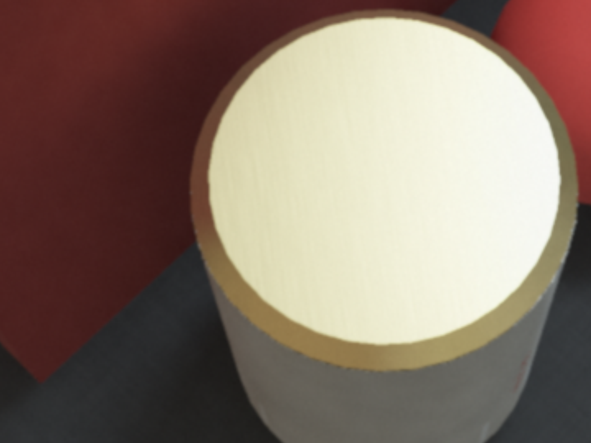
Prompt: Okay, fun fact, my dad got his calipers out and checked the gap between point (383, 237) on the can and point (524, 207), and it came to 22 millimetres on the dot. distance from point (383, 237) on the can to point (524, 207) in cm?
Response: 2.2 cm

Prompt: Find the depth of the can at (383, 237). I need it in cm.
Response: ~25.1 cm

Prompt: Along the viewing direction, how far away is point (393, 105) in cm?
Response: ~25.9 cm

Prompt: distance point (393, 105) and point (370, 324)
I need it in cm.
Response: ~3.6 cm

